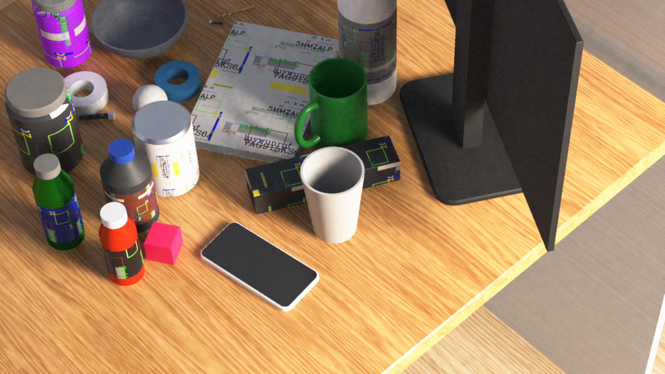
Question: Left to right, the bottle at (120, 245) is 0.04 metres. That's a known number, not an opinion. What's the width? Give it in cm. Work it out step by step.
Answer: Actual span = 4.0 cm, as given
No estimate is needed, so the answer is 4.0 cm.
